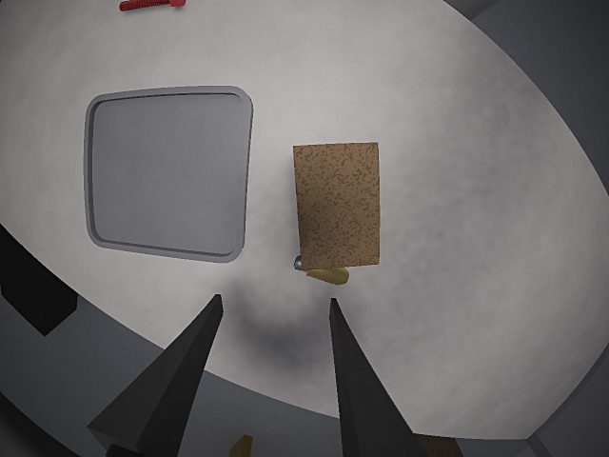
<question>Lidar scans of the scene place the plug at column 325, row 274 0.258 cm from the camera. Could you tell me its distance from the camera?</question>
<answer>It looks closer to 0.258 m, so I'd double-check that 0.258 cm.</answer>
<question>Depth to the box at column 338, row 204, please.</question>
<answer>Roughly 0.164 m.</answer>
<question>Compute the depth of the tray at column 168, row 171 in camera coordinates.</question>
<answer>Roughly 0.246 m.</answer>
